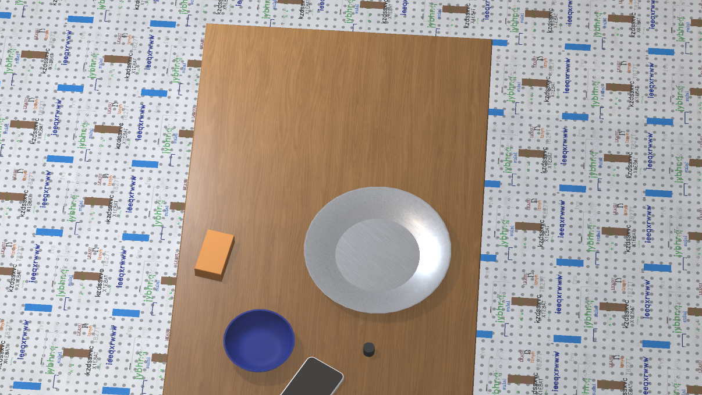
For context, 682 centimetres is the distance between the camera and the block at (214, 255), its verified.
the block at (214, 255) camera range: 682 centimetres
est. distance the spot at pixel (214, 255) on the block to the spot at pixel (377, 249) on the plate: 39 centimetres
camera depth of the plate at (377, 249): 686 centimetres
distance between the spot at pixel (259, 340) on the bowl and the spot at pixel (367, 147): 60 centimetres
